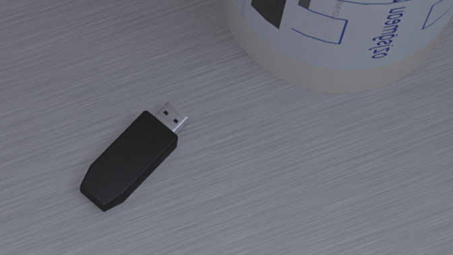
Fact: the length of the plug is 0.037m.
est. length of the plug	0.037m
